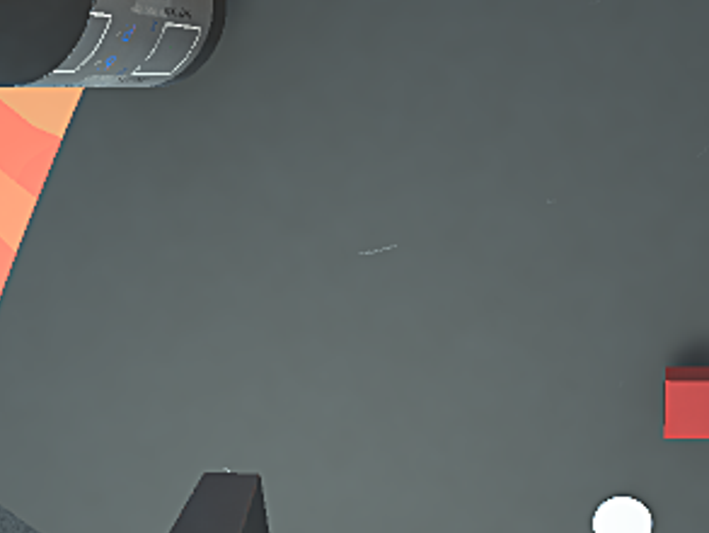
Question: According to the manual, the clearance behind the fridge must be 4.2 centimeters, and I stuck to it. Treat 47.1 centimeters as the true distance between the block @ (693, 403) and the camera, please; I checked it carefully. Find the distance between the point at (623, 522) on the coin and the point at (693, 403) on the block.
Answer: approximately 8.2 centimeters

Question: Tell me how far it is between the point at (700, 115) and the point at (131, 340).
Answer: approximately 31.9 centimeters

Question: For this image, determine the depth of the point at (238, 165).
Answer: approximately 54.3 centimeters

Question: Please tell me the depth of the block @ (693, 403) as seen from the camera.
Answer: 47.1 centimeters

